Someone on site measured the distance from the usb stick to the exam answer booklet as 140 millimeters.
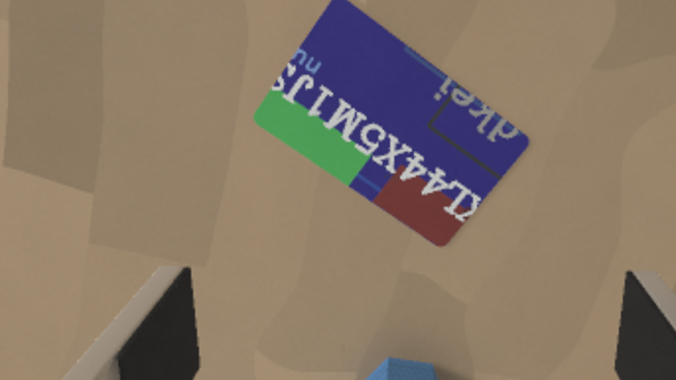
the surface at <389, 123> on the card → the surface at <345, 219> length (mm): 41
